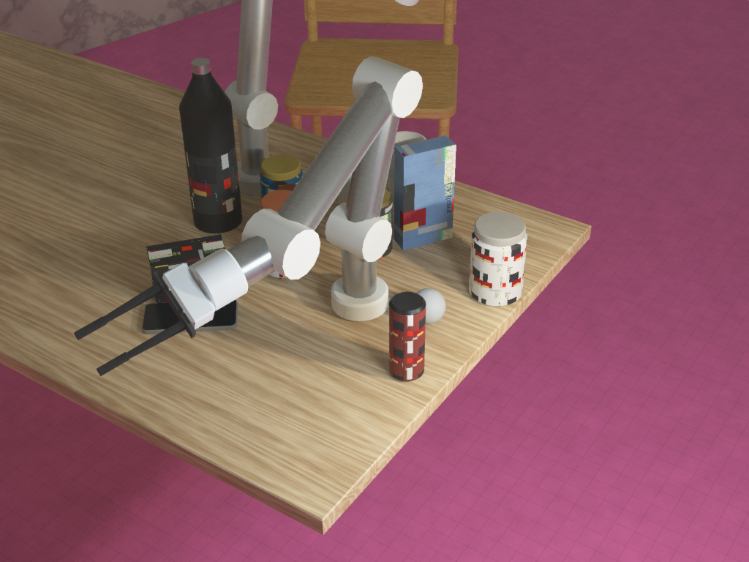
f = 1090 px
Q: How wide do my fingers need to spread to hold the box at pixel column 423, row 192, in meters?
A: 0.1 m
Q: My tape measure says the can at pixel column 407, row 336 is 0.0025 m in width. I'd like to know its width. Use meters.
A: 0.0025 m can't be right. It looks like about 0.05 m.
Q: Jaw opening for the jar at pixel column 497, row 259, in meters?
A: 0.09 m
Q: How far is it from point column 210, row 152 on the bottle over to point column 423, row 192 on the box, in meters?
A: 0.37 m
